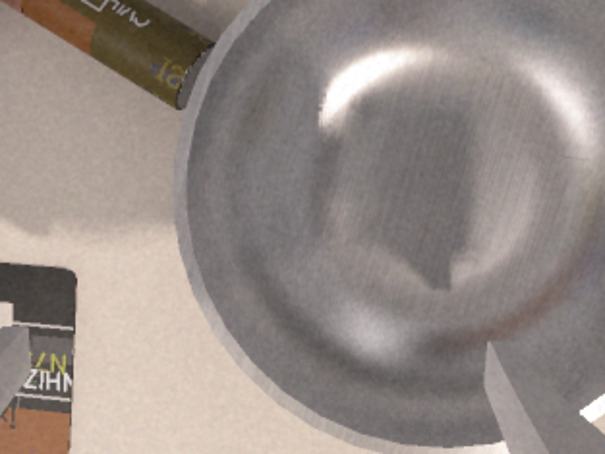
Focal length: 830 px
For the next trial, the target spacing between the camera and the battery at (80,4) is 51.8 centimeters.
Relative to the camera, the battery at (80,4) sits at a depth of 19 centimeters.
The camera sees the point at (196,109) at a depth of 17.7 centimeters.
